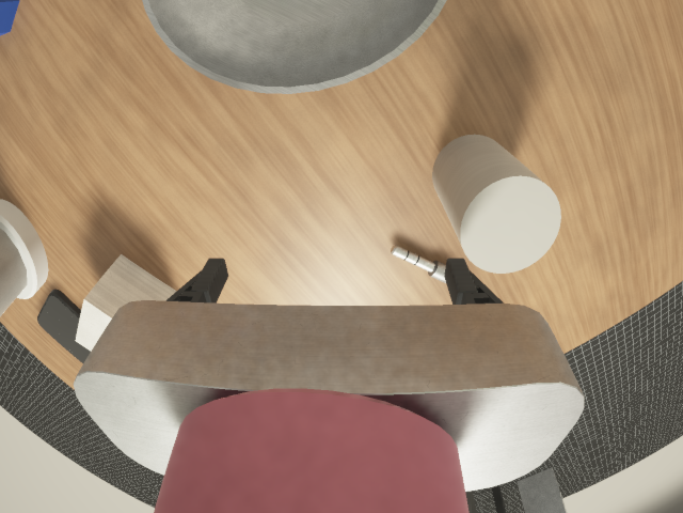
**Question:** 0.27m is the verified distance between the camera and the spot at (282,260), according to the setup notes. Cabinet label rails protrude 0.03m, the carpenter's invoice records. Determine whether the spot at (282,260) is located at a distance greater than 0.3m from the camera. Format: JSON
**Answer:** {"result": false}

